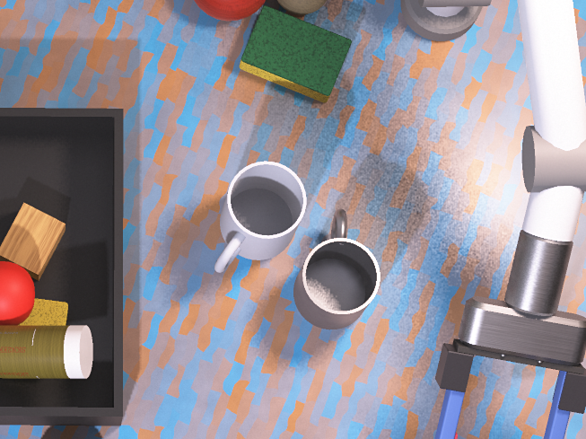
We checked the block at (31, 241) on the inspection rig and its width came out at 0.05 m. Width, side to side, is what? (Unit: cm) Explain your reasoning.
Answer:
Actual span ≈ 5.0 cm, as given
No estimate is needed, so the answer is 5.0 cm.
